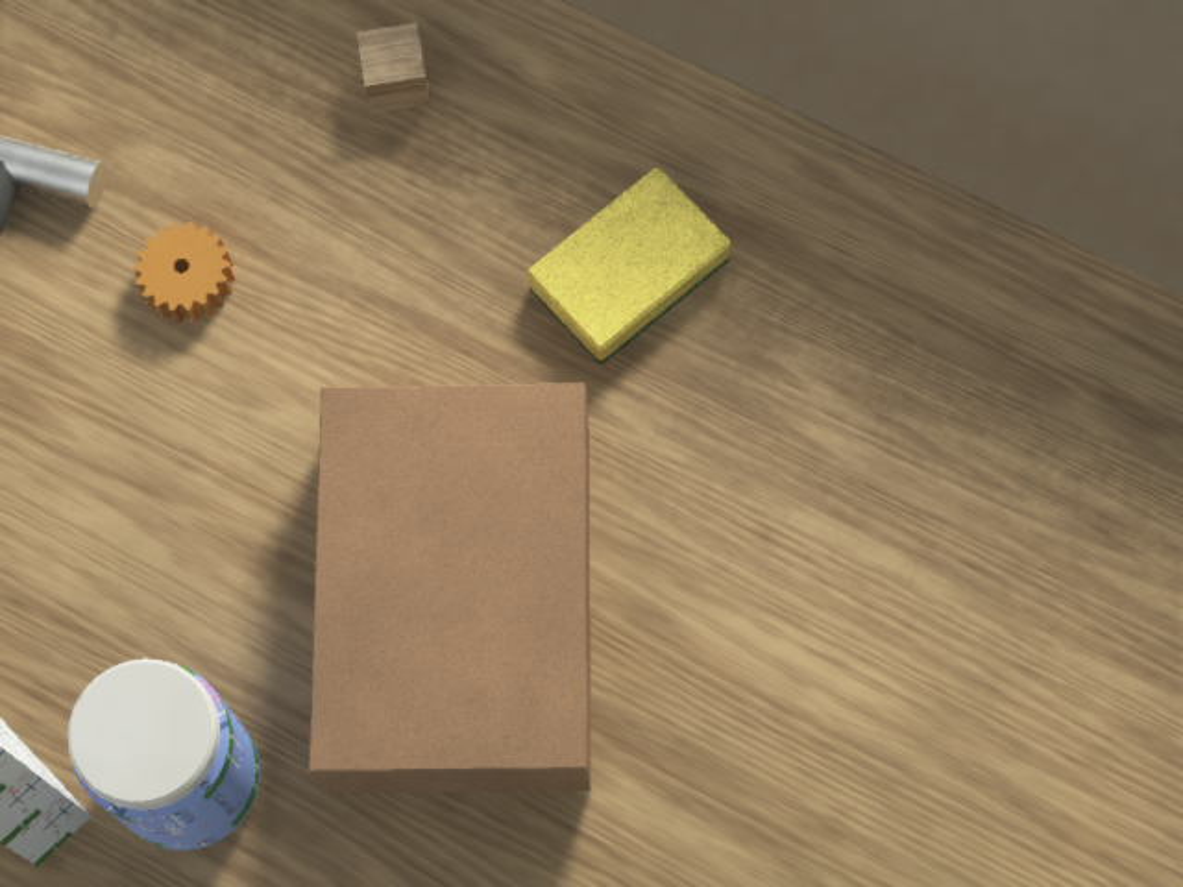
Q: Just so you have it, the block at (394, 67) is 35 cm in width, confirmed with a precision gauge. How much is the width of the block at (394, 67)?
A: I think there's been a mix-up: it looks like 35 millimetres, not 35 cm.
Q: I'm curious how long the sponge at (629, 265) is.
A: 100 millimetres
